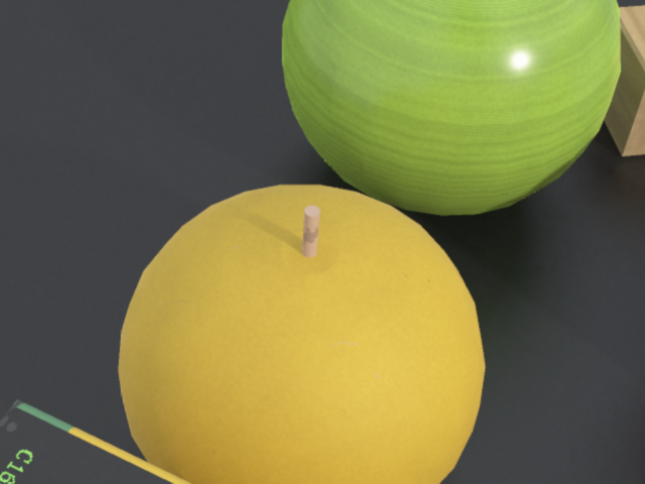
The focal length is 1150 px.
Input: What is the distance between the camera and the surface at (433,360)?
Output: 19cm.
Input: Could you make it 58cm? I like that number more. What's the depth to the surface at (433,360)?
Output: 19cm.
